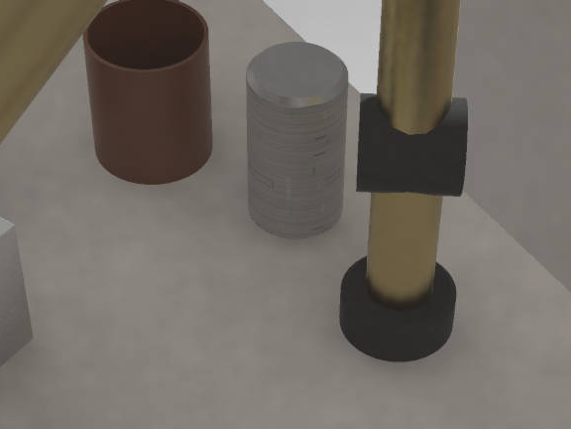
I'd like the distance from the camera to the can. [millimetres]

About 1023 mm

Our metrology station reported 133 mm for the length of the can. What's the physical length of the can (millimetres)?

133 mm

